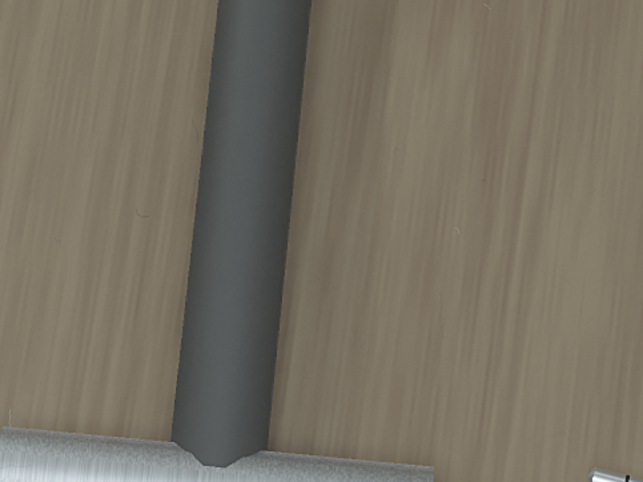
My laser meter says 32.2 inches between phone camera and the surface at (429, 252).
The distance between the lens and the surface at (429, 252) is 32.2 inches.
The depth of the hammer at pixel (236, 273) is 31 inches.
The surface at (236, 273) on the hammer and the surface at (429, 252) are 2.3 inches apart.
